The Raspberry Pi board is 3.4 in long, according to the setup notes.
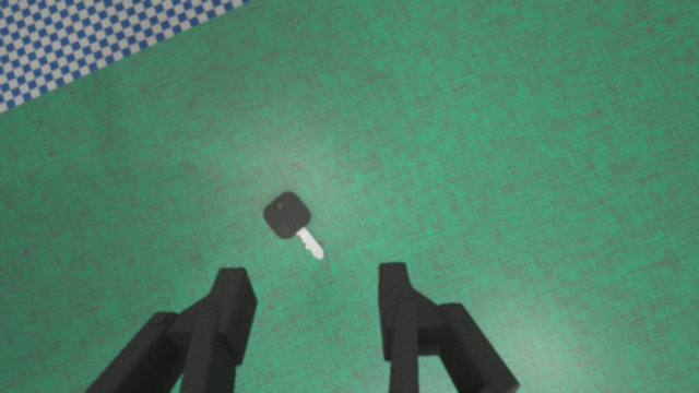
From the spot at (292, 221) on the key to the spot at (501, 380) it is 6 in.
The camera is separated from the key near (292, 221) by 8 in.
